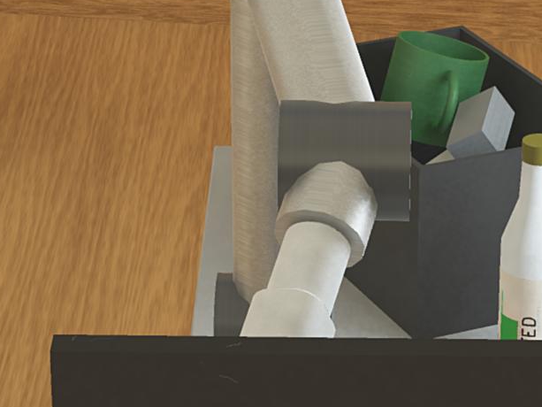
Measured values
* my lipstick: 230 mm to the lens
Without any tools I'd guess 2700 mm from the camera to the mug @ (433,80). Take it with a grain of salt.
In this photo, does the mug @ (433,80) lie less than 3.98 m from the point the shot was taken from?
Yes
